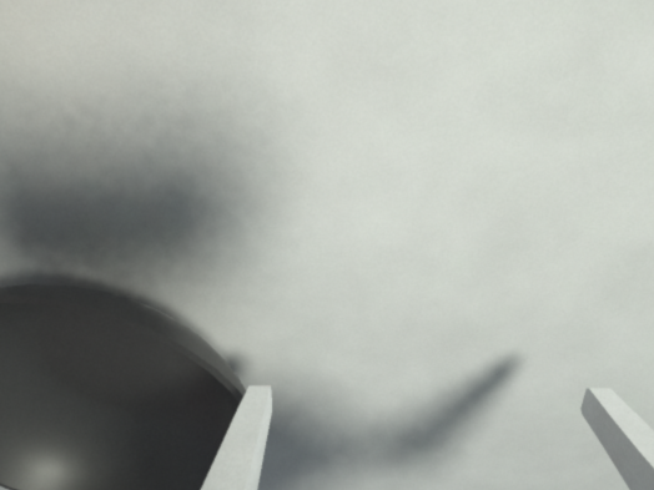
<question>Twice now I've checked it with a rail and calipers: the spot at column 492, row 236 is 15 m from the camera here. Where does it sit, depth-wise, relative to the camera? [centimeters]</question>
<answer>I think there's been a mix-up: it looks like 14.7 cm, not 15 m.</answer>
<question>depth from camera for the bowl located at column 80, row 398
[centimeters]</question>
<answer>20.3 cm</answer>
